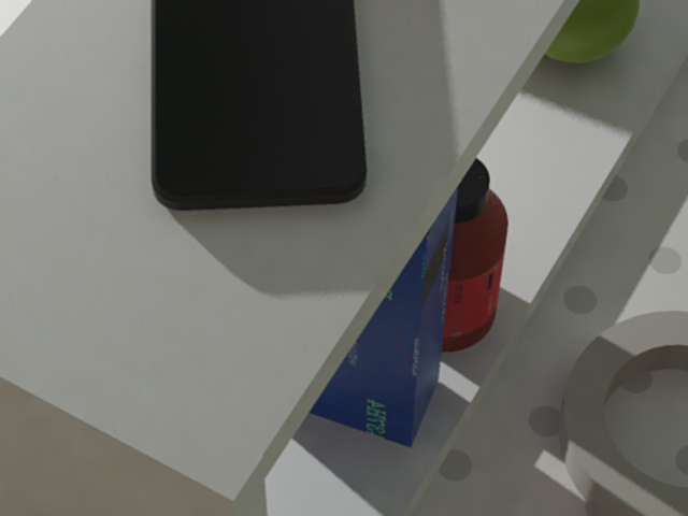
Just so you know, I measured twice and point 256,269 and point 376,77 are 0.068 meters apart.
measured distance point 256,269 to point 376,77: 0.068 meters
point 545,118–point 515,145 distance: 0.018 meters
